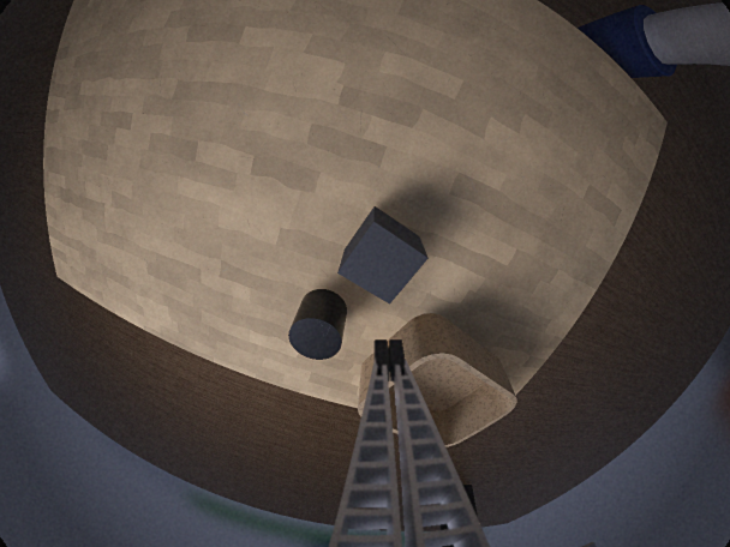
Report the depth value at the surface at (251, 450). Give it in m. 1.815 m
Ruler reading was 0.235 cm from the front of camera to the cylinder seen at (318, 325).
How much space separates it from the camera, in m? It looks closer to 0.235 m, so I'd double-check that 0.235 cm.
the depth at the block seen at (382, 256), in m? 0.205 m
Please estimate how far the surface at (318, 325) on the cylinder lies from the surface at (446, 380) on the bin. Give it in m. 0.193 m
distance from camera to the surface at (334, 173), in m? 0.226 m
